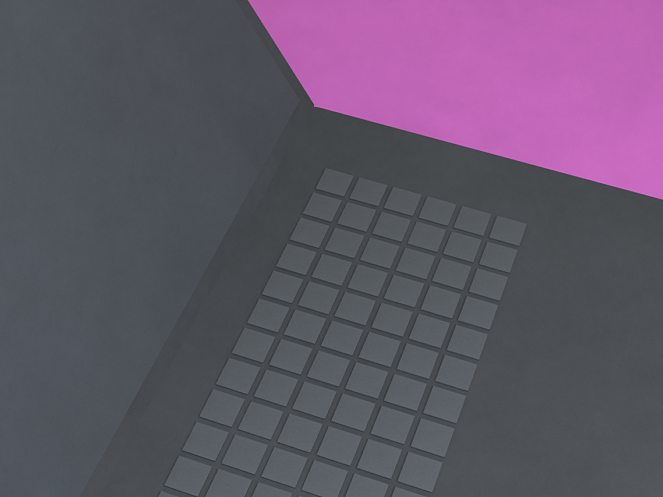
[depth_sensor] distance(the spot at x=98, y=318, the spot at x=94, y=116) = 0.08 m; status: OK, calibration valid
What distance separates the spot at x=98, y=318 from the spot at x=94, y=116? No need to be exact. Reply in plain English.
0.08 m
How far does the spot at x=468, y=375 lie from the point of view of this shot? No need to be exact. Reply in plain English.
That's 0.53 m.
